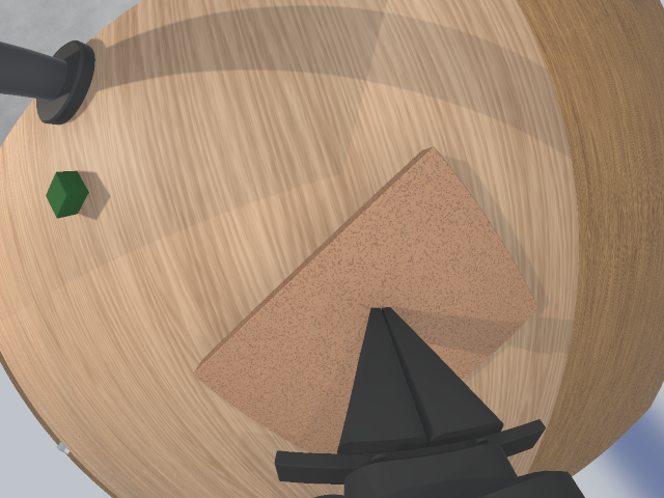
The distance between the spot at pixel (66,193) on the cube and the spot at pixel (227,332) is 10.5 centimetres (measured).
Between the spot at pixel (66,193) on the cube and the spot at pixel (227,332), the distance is 10.5 centimetres.
